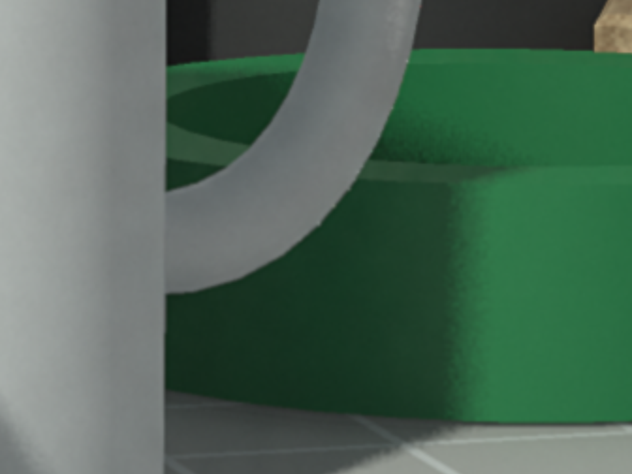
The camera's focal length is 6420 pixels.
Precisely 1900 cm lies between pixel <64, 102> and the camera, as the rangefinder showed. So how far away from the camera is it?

That 1900 cm doesn't fit this picture. I'd estimate 56.7 cm.

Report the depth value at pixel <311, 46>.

~62.5 cm

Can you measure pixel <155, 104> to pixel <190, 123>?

~11.9 cm

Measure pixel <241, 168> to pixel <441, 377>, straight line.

~3.5 cm

